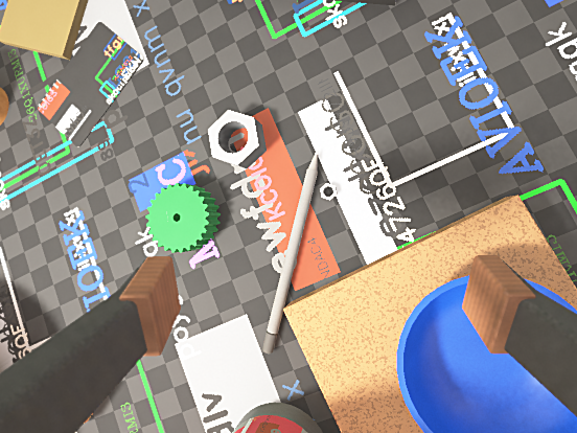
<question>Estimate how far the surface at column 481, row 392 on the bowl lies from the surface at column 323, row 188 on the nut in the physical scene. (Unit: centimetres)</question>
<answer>14</answer>
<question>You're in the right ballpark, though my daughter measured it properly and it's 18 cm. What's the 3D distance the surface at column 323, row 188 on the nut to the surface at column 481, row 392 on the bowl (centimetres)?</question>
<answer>18</answer>
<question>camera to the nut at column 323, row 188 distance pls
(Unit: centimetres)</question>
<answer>28</answer>
